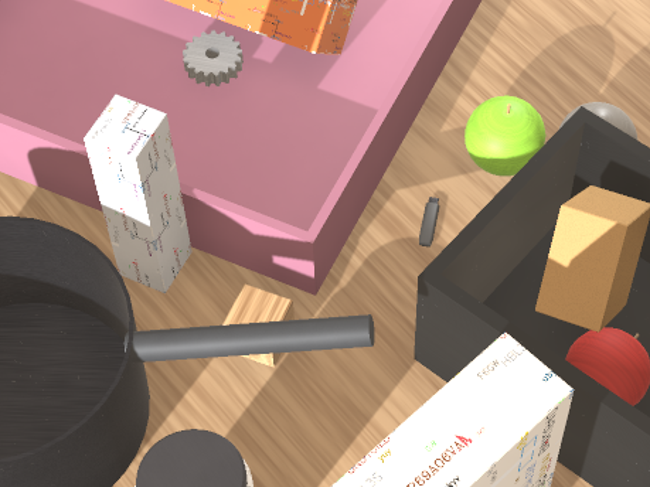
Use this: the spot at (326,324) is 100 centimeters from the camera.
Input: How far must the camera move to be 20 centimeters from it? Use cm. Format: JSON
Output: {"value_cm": 80}
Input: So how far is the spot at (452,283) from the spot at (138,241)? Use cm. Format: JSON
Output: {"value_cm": 24.7}
